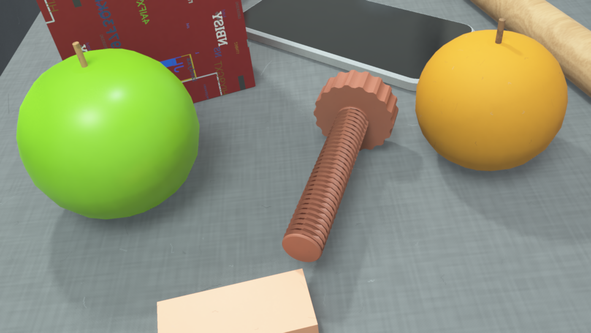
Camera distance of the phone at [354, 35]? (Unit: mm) Depth: 337 mm.
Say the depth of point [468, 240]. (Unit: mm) Close to 225 mm.
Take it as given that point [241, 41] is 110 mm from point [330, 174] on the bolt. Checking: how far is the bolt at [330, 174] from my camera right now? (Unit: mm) 219 mm from the camera.
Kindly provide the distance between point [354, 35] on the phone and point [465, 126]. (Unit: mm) I get 133 mm.
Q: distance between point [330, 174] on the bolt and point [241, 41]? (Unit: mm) It's 110 mm, as stated.
